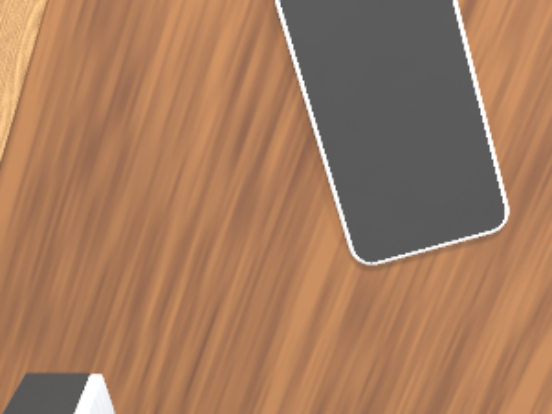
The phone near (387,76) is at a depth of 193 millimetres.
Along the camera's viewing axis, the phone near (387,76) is 193 millimetres out.
